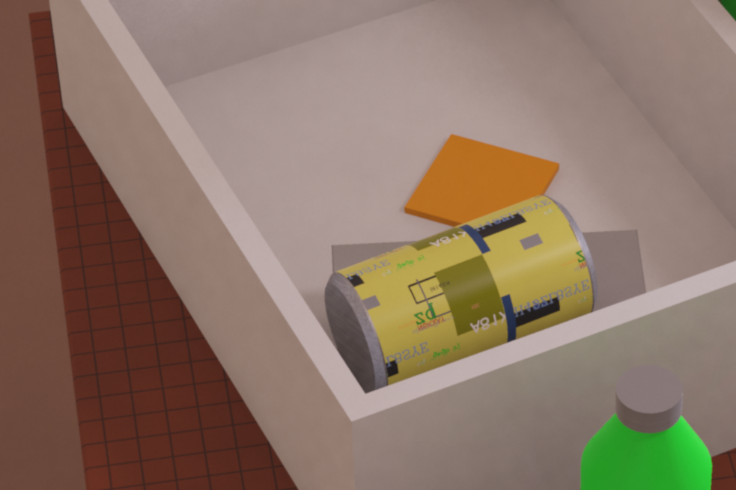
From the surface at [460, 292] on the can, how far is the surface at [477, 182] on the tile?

about 22 centimeters

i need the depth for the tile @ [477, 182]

about 178 centimeters

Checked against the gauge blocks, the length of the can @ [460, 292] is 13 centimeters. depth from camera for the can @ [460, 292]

about 154 centimeters

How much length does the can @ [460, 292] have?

13 centimeters

